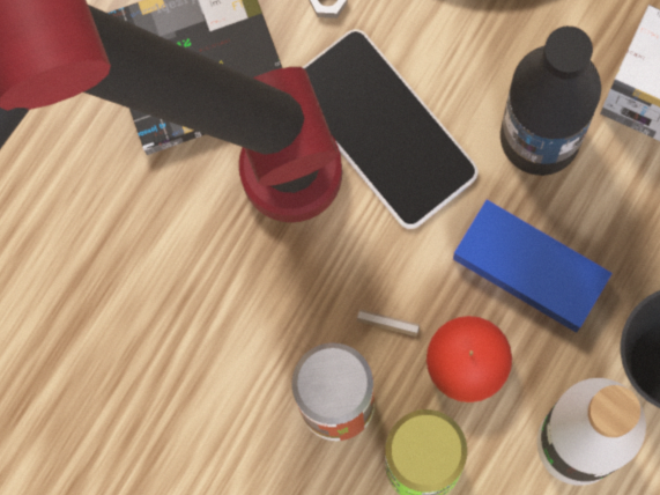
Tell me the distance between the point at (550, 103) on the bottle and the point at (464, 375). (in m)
0.21 m

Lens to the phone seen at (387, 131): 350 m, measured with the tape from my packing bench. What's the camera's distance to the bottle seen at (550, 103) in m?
1.3 m

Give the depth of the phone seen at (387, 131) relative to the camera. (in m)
About 1.46 m, going by the photo. Is 350 m a typo?

